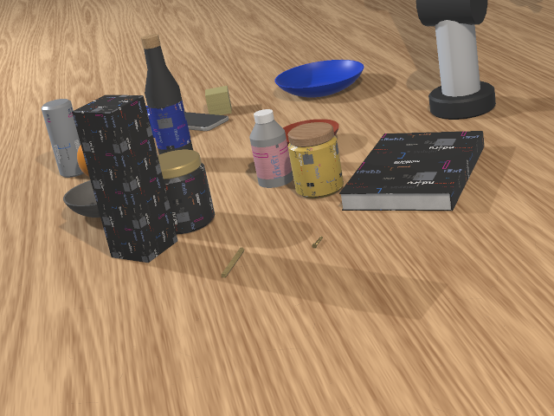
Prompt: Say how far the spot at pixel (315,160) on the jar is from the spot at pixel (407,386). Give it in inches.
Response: 20.2 inches

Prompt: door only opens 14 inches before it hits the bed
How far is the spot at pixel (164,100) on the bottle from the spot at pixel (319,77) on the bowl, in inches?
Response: 19.2 inches

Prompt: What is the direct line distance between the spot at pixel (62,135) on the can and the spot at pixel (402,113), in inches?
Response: 24 inches

